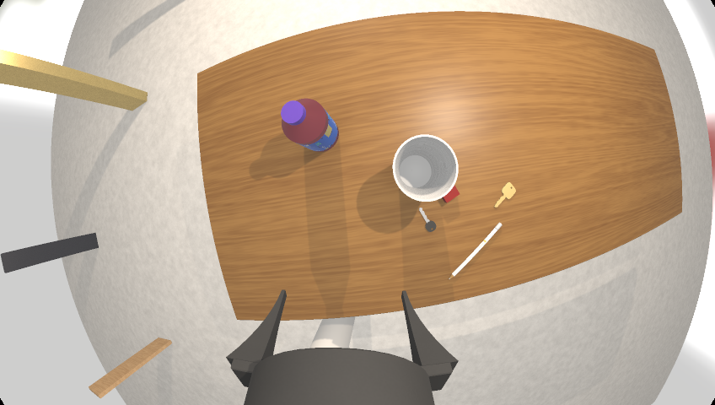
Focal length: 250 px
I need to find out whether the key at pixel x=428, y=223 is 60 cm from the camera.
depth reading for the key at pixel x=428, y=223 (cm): 44.2
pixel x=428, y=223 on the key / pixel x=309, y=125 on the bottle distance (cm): 26.6
